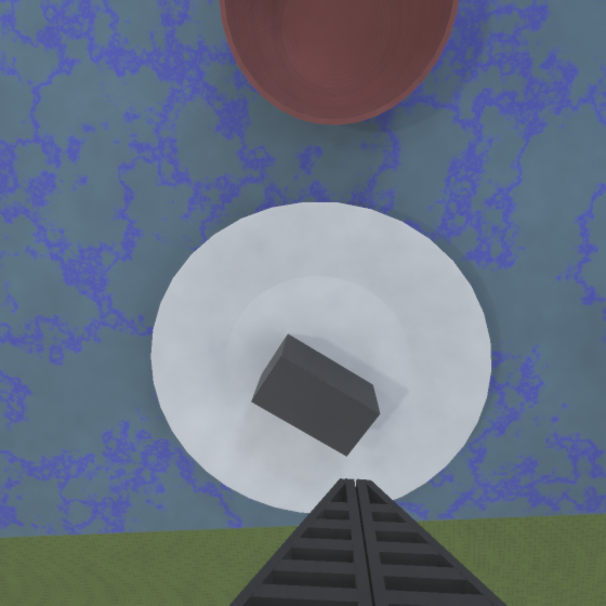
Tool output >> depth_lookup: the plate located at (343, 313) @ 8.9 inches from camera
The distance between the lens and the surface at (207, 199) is 8.5 inches.
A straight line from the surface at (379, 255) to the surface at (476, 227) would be 2.3 inches long.
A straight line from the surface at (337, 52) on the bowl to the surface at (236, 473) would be 9.9 inches long.
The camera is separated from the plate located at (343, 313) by 8.9 inches.
